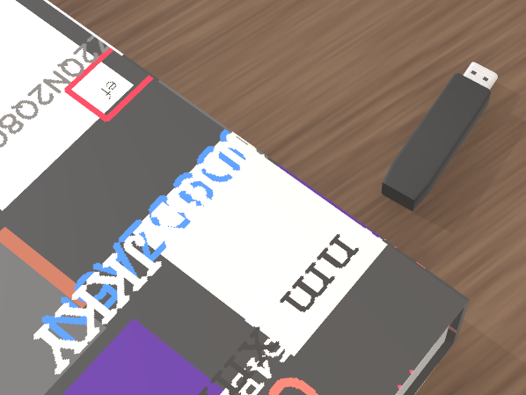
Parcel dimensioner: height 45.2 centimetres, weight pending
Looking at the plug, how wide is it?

1.2 centimetres

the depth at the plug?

27.1 centimetres

